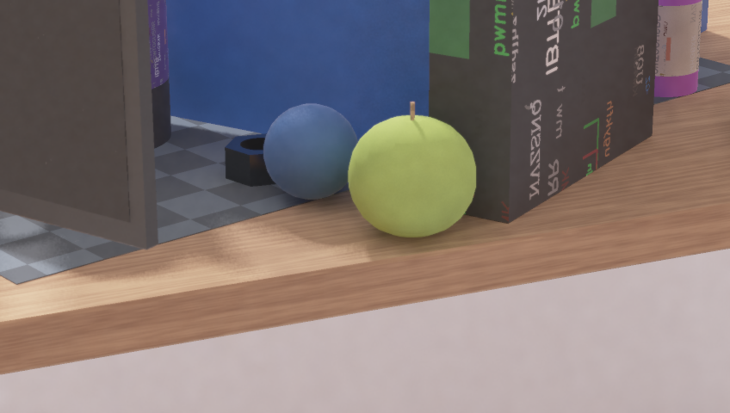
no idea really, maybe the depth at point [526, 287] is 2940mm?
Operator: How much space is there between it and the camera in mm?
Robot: 2109mm
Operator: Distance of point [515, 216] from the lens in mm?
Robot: 1130mm
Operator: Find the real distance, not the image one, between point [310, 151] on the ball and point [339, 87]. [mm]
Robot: 120mm
